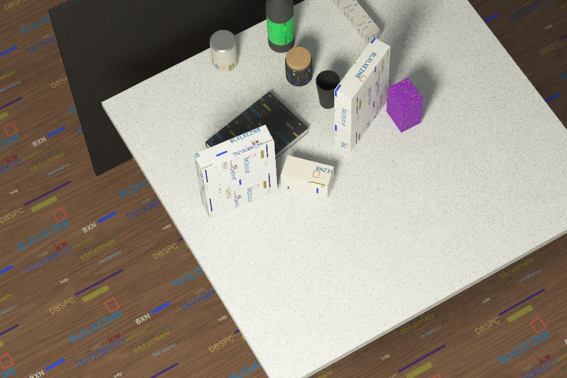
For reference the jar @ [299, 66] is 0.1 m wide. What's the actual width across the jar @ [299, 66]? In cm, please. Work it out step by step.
Real size = 10.0 cm (your figure)
Answer: 10.0 cm
